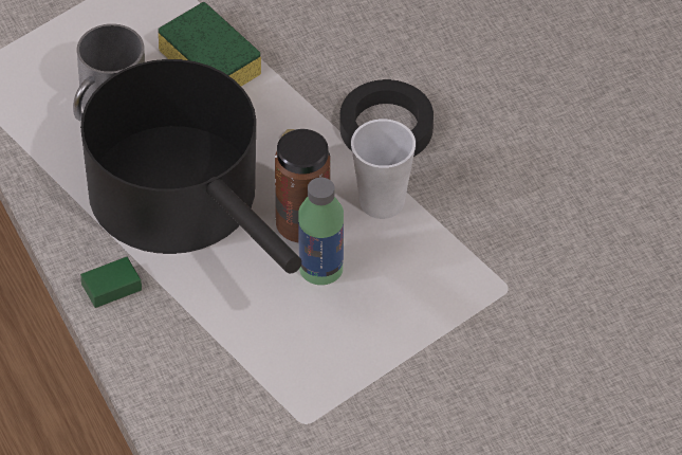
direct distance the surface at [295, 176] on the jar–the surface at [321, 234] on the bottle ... 0.07 m
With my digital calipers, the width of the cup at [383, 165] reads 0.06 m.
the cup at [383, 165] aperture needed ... 0.06 m
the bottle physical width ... 0.05 m
